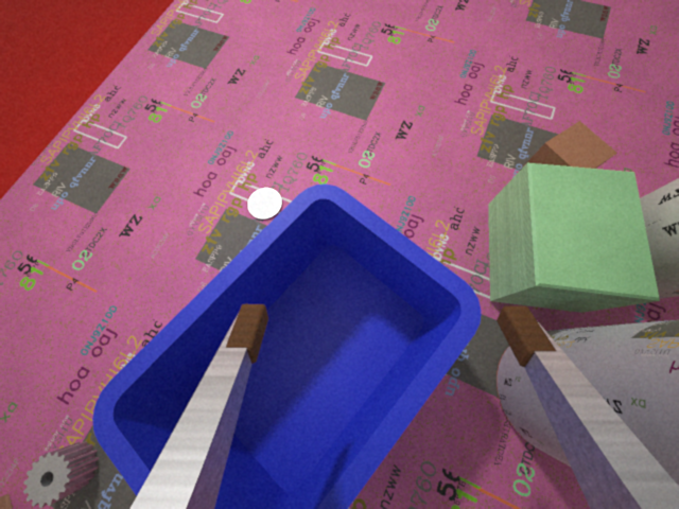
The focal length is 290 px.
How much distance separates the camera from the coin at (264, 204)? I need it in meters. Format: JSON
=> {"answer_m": 0.212}
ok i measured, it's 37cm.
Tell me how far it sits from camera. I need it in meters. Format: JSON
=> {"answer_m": 0.37}
